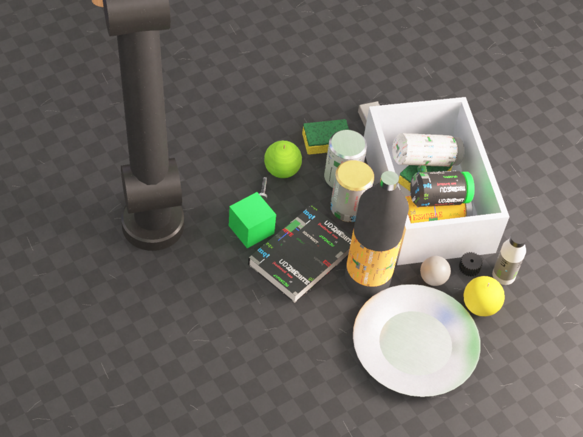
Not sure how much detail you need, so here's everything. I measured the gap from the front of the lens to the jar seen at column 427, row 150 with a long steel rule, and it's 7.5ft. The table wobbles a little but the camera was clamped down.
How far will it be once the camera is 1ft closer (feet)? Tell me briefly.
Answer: That comes to 6.5ft.
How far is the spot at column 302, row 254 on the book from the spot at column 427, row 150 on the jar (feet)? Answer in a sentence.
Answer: A string stretched from the spot at column 302, row 254 on the book to the spot at column 427, row 150 on the jar would measure 1.1ft.
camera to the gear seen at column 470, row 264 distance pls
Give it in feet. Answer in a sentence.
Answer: The camera is separated from the gear seen at column 470, row 264 by 7.3ft.
